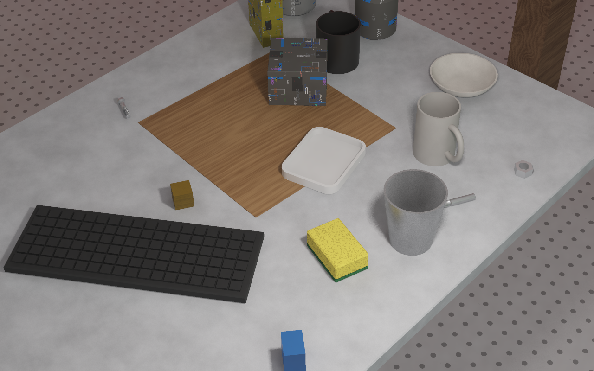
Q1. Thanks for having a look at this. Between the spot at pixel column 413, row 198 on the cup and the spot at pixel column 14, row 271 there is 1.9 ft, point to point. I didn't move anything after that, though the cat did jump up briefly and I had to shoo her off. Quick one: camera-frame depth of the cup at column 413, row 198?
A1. 4.4 ft

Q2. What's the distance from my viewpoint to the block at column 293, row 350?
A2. 3.9 ft

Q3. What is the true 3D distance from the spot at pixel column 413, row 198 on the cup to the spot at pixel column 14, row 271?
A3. 1.9 ft

